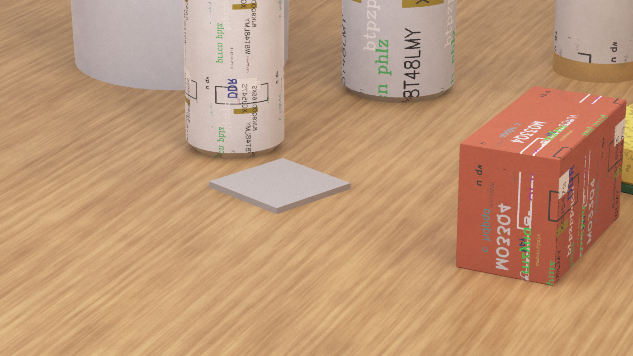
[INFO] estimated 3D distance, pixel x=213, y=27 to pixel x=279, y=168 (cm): 10
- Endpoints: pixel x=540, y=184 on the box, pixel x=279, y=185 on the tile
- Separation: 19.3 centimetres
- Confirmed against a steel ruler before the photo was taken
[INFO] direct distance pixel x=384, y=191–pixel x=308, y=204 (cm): 4.9
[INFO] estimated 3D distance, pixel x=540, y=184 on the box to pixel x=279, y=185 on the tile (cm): 19.3
